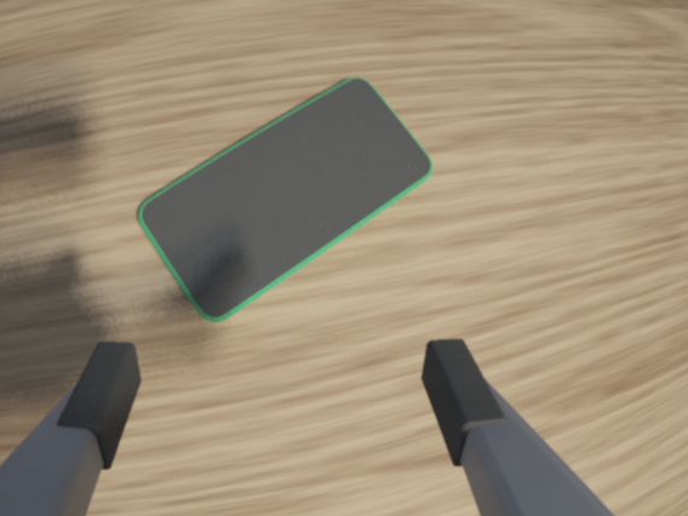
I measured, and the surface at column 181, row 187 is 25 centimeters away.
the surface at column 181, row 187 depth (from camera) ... 25 centimeters
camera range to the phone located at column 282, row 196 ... 26 centimeters
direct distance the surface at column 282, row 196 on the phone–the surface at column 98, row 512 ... 19 centimeters
